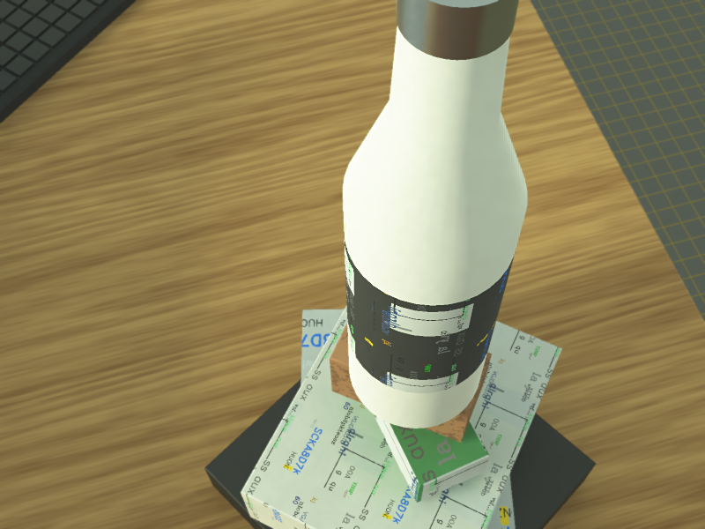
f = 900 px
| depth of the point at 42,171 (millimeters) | 692 |
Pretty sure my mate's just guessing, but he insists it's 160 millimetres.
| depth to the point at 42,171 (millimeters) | 692 |
